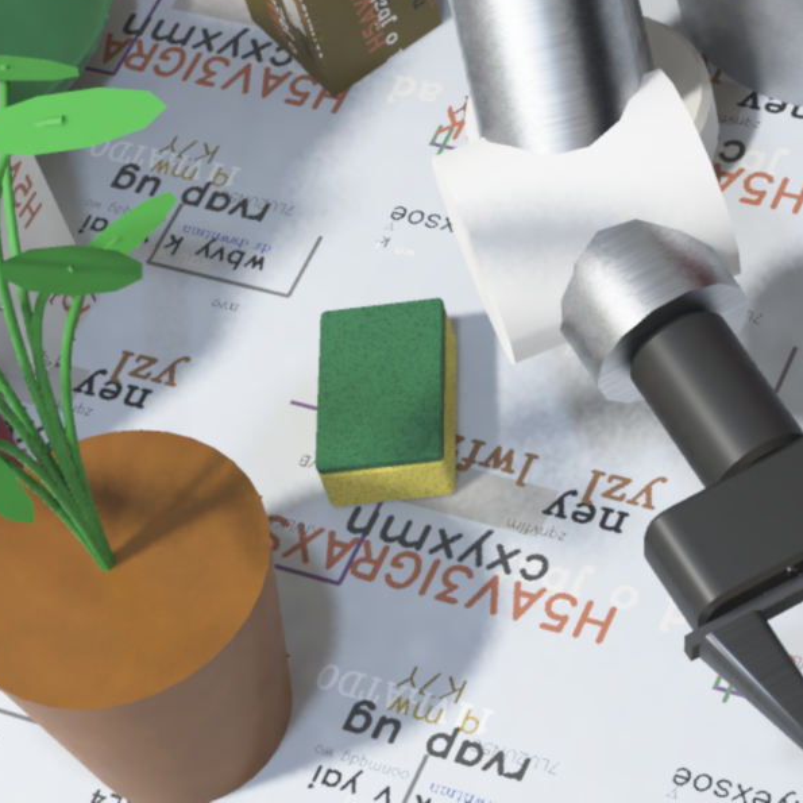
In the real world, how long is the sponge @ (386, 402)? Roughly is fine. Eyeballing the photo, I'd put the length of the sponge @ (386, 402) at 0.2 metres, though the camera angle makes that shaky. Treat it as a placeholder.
0.1 metres

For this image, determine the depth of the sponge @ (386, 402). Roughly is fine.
1.5 metres

